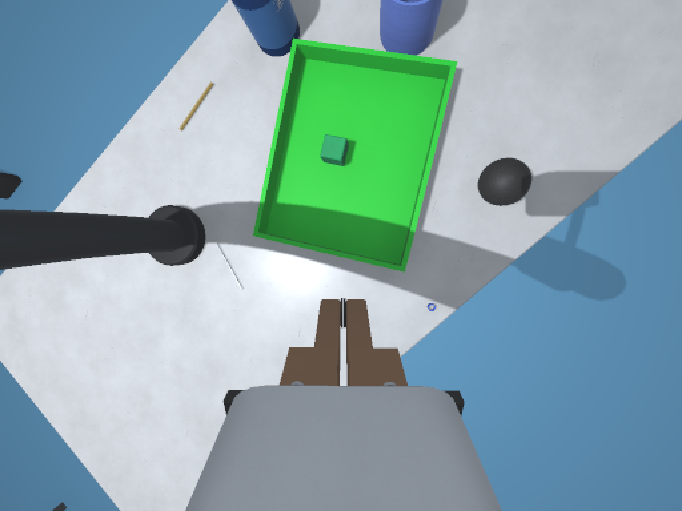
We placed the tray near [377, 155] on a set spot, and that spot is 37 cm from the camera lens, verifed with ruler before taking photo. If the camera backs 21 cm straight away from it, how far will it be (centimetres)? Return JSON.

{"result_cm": 58}

